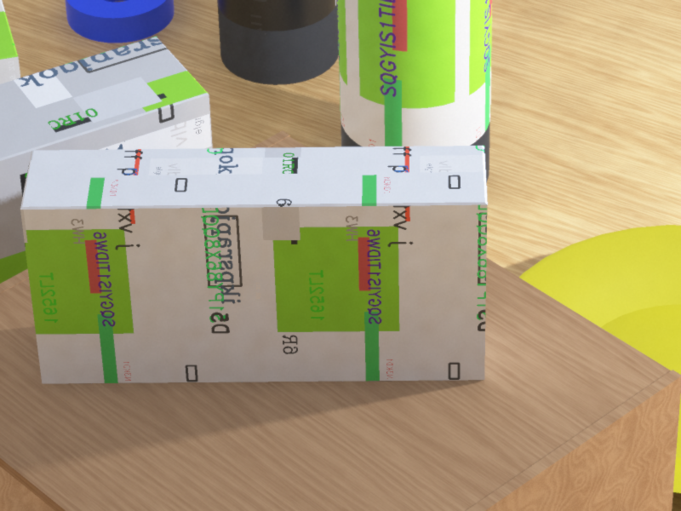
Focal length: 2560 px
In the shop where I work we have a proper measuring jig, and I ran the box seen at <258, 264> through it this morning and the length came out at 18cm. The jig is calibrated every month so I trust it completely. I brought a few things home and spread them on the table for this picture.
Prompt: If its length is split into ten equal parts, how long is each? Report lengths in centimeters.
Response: 1.8cm

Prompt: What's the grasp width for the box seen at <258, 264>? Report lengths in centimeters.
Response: 9.7cm

